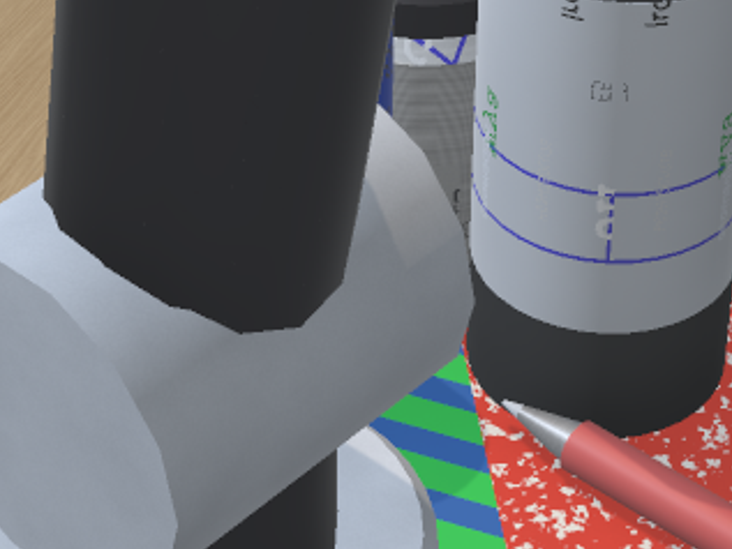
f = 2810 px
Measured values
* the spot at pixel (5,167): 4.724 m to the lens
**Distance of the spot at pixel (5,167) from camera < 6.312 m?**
Yes

